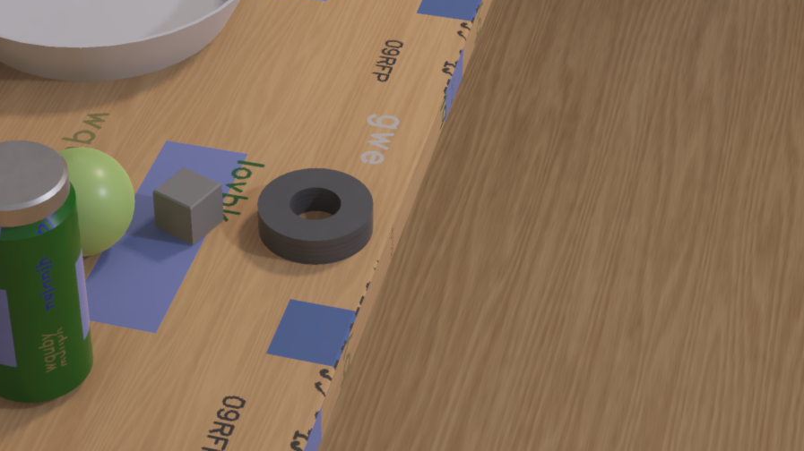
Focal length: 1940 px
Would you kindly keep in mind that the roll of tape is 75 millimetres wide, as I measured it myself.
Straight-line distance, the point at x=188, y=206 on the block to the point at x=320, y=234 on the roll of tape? ~88 millimetres
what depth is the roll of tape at ~1261 millimetres
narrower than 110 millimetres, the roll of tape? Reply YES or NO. YES
